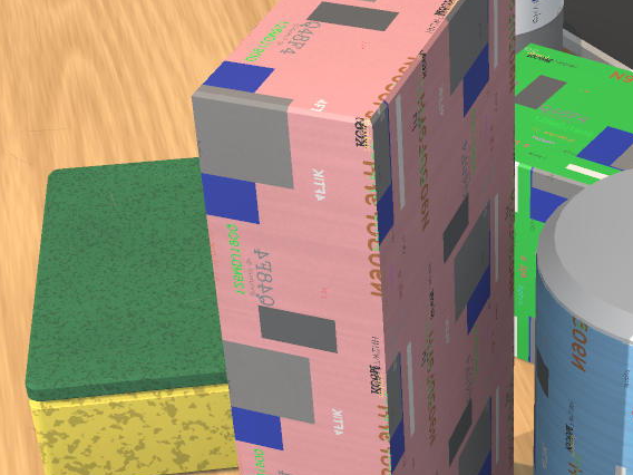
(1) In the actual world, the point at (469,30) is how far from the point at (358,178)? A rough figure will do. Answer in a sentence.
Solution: A string stretched from the point at (469,30) to the point at (358,178) would measure 2 inches.
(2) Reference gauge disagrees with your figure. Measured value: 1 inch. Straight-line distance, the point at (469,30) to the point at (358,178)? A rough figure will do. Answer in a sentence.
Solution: Between the point at (469,30) and the point at (358,178), the distance is 1 inch.
